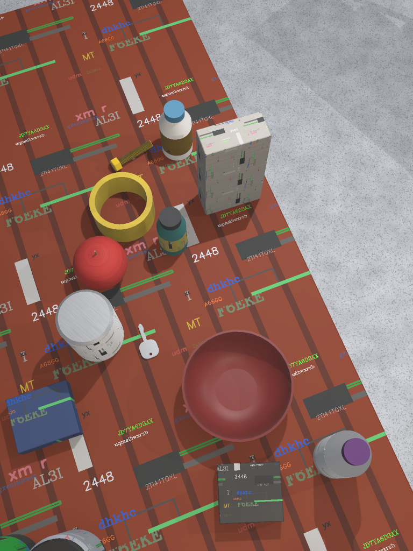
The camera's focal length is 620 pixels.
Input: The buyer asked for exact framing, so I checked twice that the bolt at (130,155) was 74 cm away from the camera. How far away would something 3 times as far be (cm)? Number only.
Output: 222
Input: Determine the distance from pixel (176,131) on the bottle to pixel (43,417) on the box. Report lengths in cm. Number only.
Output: 33.7
